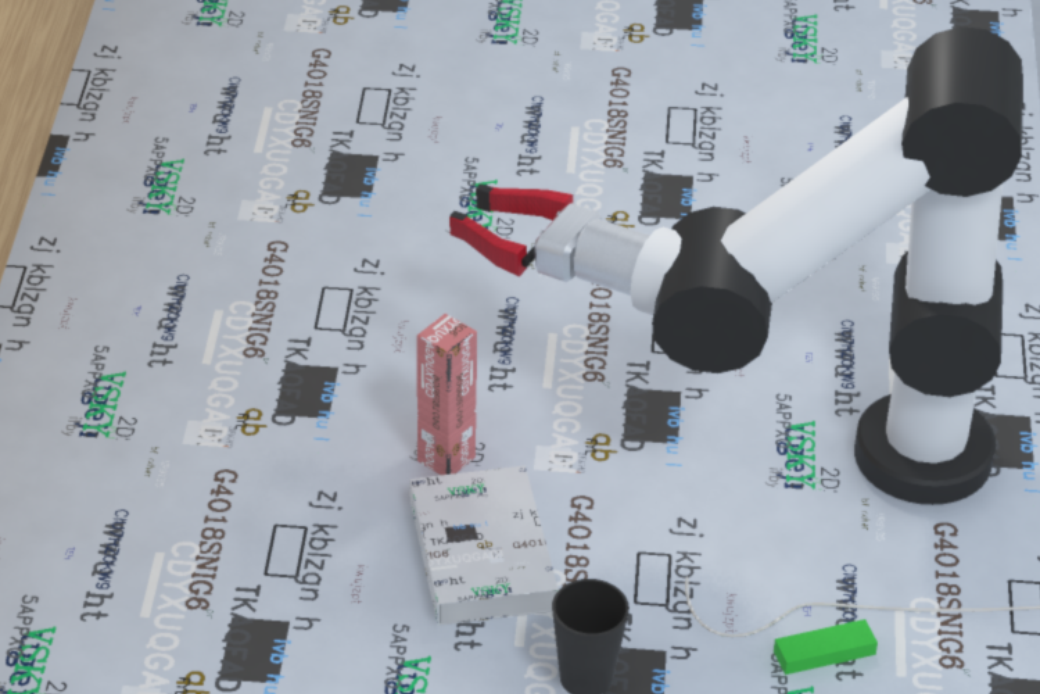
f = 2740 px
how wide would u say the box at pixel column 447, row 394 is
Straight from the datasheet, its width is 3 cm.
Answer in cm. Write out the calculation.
True size = 3.0 cm (as stated)
Answer: 3.0 cm
